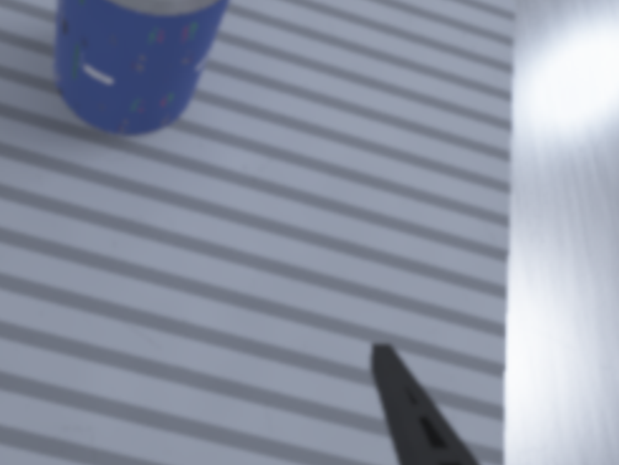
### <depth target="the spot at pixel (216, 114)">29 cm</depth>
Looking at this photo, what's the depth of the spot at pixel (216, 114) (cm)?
29

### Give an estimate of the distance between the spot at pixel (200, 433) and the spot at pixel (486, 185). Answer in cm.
15.8

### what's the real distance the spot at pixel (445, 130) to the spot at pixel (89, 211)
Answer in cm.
15.6

